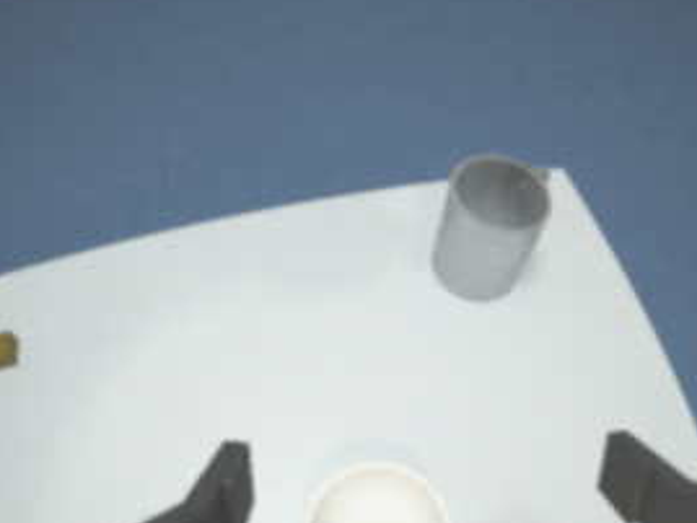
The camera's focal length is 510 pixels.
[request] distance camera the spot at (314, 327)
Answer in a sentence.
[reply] The spot at (314, 327) has a depth from the camera of 13.2in.
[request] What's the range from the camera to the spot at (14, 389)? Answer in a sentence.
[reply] The depth of the spot at (14, 389) is 11.9in.
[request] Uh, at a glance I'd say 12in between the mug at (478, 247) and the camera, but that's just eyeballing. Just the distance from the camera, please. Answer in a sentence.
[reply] The mug at (478, 247) is at a depth of 11.8in.
